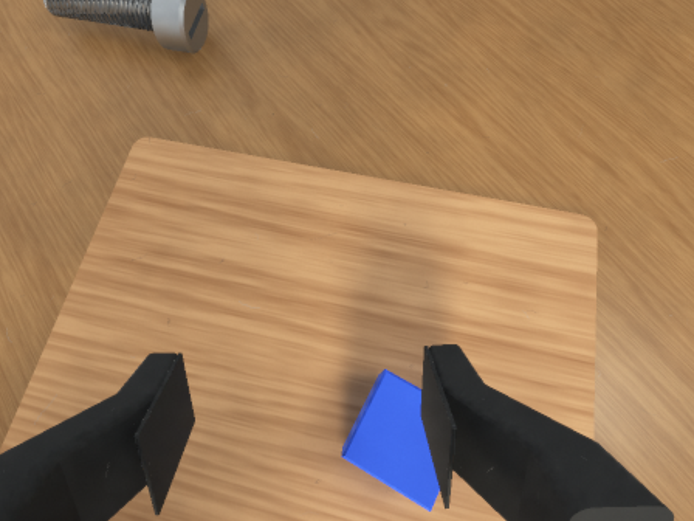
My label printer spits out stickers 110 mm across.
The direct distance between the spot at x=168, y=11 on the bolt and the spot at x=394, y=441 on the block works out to 258 mm.
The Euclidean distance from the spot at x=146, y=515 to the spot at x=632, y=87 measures 351 mm.
